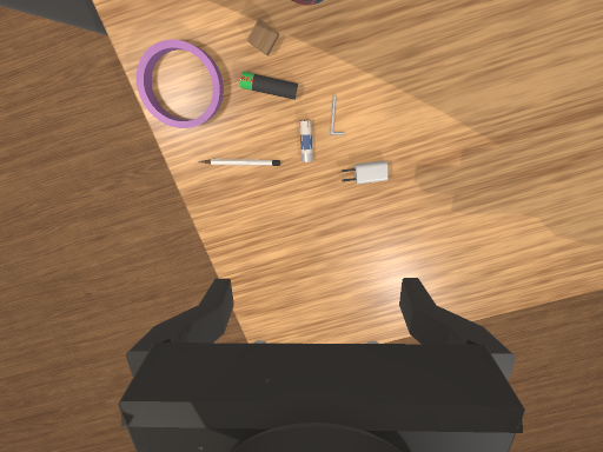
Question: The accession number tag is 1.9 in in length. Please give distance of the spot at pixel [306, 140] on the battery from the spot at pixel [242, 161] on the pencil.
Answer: 3.4 in

